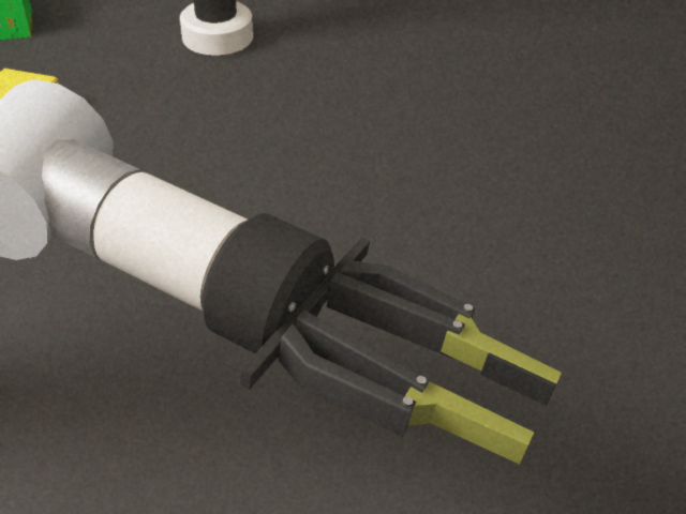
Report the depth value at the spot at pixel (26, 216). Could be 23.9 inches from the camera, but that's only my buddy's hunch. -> Approximately 17.8 inches
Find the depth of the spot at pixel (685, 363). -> Approximately 26.6 inches
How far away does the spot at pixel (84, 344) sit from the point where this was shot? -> Approximately 26.6 inches
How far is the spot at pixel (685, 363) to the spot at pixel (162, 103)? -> Approximately 23.2 inches
